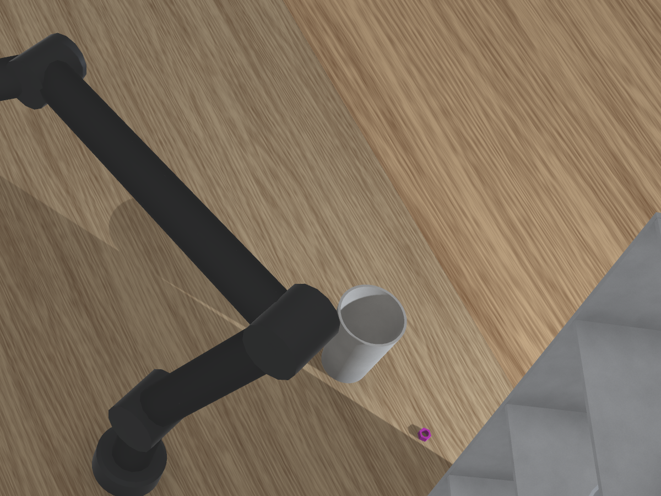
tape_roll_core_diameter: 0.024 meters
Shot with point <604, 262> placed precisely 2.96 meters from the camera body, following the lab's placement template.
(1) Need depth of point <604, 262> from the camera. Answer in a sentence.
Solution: That's 2.96 meters.
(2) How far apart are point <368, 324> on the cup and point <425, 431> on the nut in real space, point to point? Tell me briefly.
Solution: 0.14 meters
